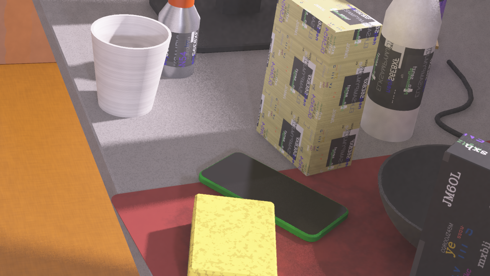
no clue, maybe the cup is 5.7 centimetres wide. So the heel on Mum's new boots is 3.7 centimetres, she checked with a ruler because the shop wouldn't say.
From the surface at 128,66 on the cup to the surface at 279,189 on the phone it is 20.4 centimetres.
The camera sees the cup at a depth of 98.7 centimetres.
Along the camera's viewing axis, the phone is 93.3 centimetres out.
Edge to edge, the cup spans 7.3 centimetres.
